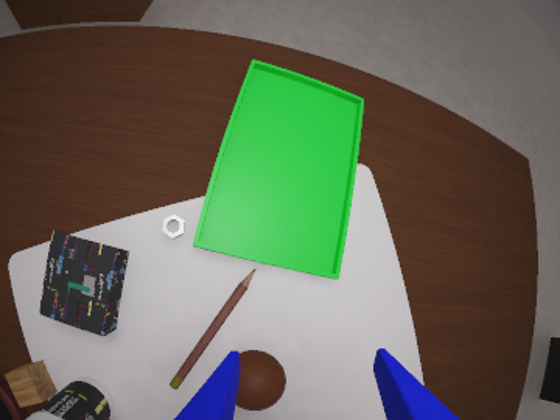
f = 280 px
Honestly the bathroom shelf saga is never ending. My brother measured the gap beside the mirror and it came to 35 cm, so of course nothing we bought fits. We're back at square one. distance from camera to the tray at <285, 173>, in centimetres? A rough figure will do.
Measured from the camera, the tray at <285, 173> is 29 cm away.
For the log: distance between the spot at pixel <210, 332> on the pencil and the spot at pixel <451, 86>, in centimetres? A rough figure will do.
Measured point to point, the spot at pixel <210, 332> on the pencil and the spot at pixel <451, 86> are 175 cm apart.
